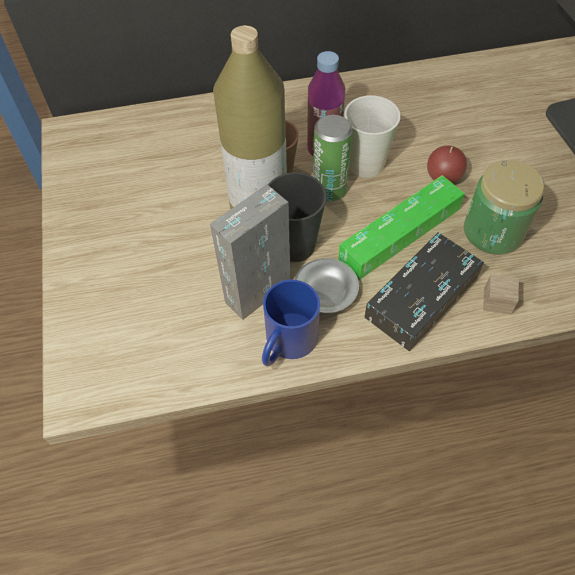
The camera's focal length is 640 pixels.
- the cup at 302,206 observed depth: 91.4 cm
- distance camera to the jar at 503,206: 84.4 cm
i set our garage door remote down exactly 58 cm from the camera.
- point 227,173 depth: 88 cm
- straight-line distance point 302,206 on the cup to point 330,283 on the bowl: 11.8 cm
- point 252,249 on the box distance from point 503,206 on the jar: 34.3 cm
